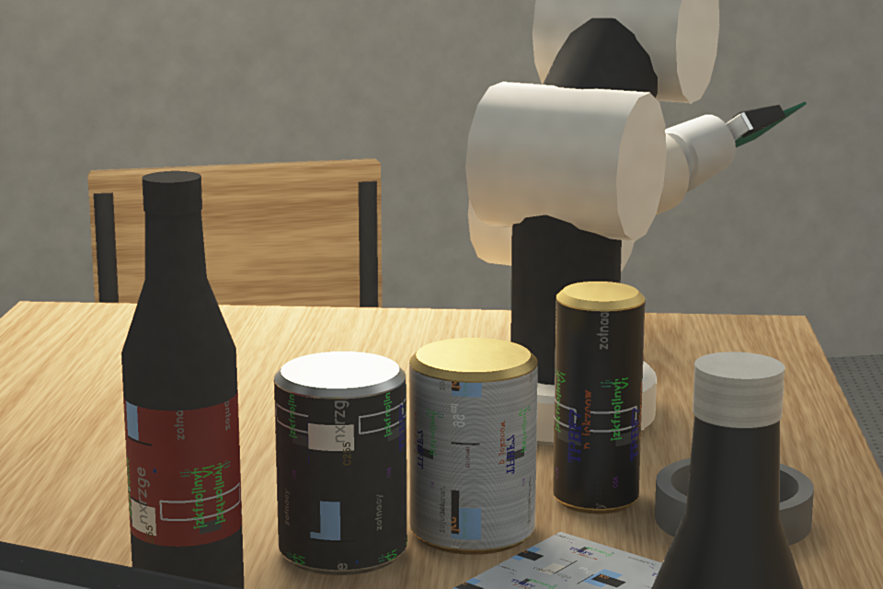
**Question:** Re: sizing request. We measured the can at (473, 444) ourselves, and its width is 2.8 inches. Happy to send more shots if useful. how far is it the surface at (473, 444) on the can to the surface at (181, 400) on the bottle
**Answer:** I get 6.8 inches.

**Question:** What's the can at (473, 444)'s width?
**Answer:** From what you told me, 2.8 inches.

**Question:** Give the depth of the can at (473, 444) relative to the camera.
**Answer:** The camera is 38 inches from the can at (473, 444).

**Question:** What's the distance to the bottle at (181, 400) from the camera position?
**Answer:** It's 34.6 inches away.

